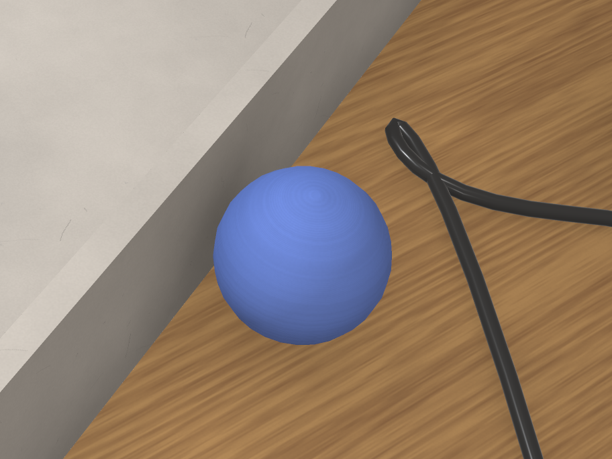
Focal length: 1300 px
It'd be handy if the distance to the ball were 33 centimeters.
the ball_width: 6 centimeters
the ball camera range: 41.7 centimeters
